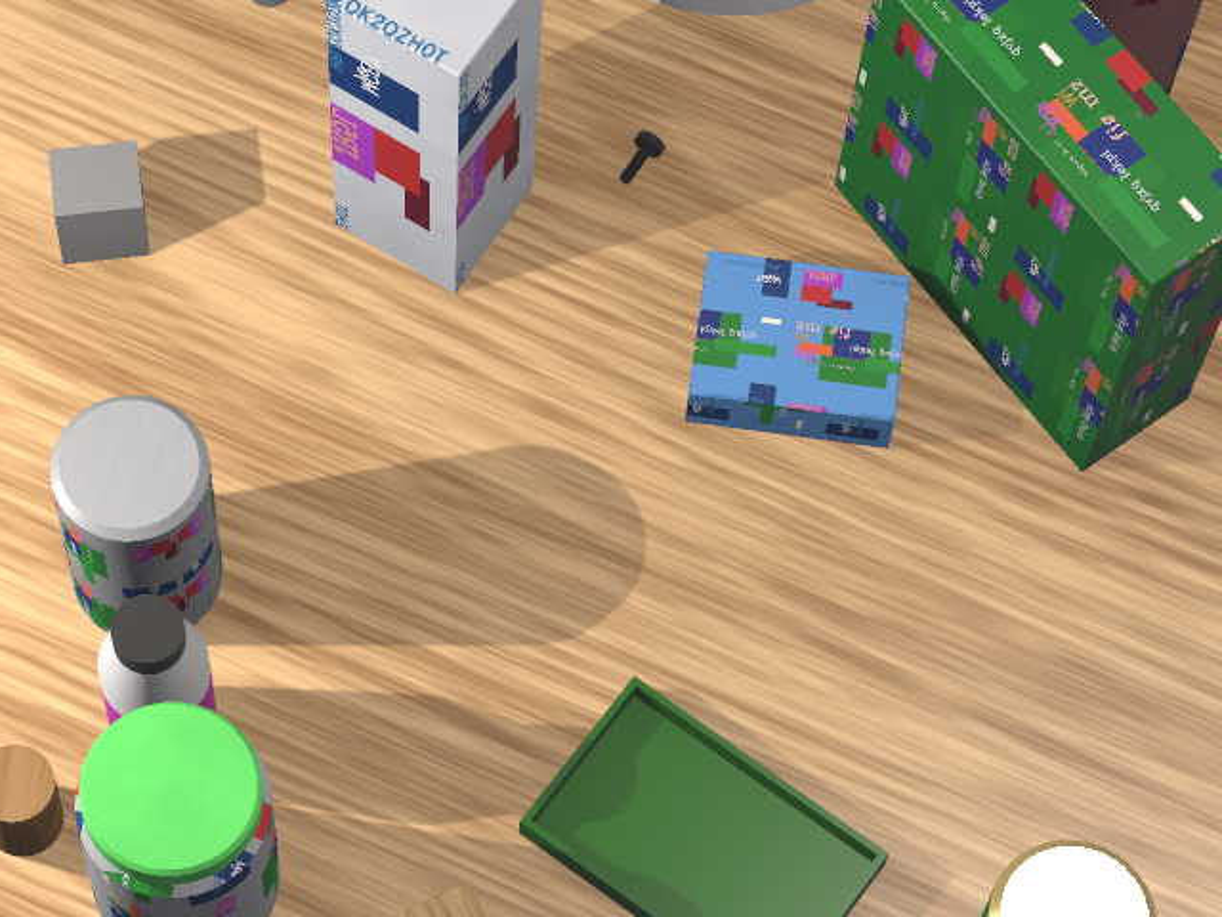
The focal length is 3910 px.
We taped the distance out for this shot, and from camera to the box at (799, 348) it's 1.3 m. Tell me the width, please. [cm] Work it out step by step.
Depth ≈ 130.0 cm (from the question)
Edge pixels: (698, 335), (900, 362)
Size in pixels = sqrt((900 - 698)^2 + (362 - 335)^2) = 204 px
Actual size = depth * size in pixels / focal length = 130.0 * 204 / 3910 = 6.8 cm
